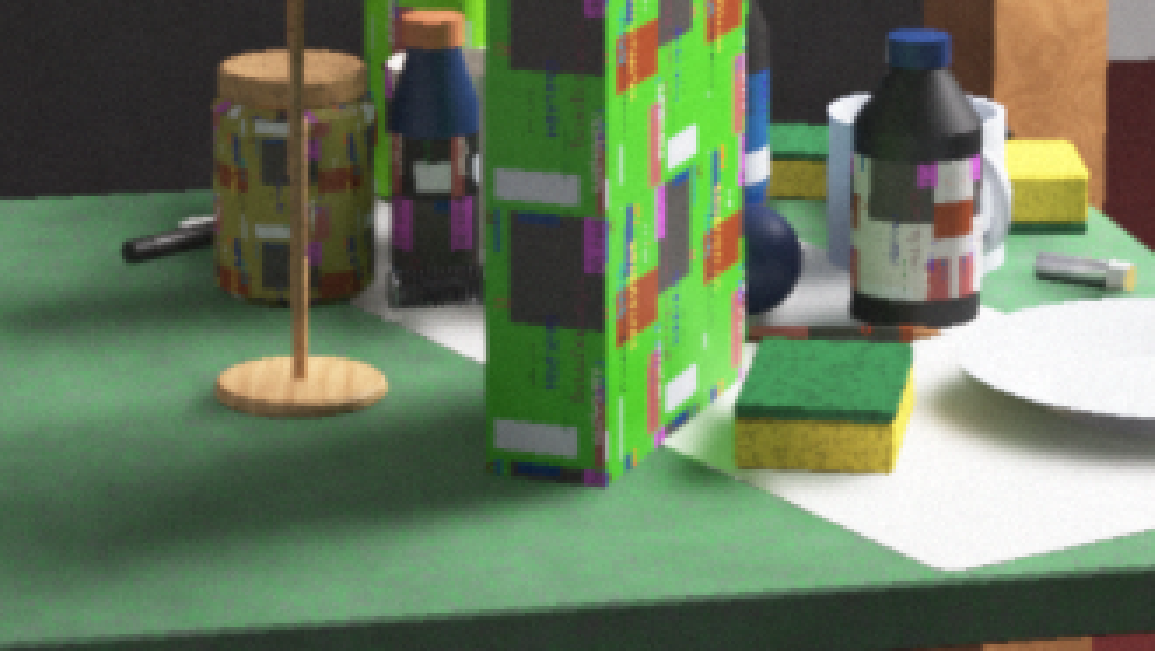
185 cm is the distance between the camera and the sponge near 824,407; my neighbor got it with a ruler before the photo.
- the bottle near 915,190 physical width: 6 cm
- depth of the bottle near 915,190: 206 cm
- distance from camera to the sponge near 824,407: 185 cm
